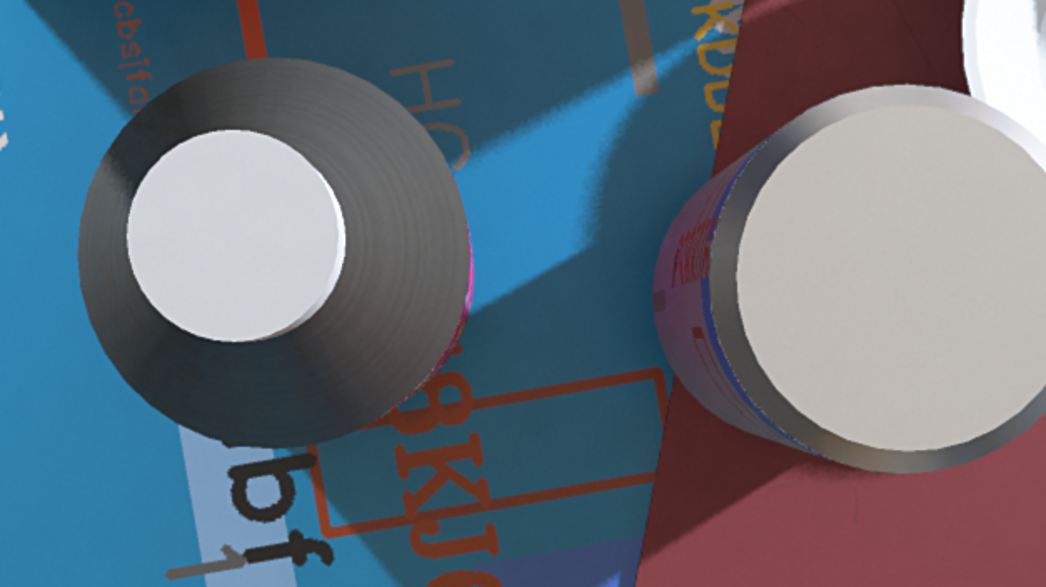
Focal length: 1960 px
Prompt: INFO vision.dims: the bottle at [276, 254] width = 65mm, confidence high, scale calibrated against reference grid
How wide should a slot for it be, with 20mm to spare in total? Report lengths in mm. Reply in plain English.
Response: That comes to 85mm.

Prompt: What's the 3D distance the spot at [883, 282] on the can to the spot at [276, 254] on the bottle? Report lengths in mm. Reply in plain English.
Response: The Euclidean distance from the spot at [883, 282] on the can to the spot at [276, 254] on the bottle measures 109mm.

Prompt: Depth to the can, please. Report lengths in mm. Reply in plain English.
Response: The can is at a depth of 328mm.

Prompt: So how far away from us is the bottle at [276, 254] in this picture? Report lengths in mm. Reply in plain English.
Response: The bottle at [276, 254] has a depth from the camera of 277mm.

